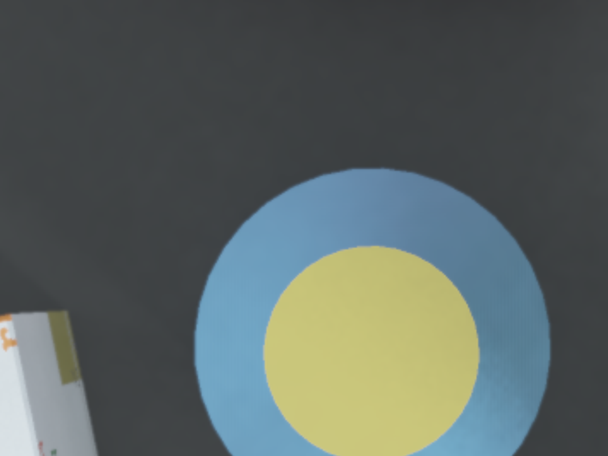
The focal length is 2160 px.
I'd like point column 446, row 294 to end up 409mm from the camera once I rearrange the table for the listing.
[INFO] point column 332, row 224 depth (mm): 330
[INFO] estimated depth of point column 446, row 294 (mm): 301
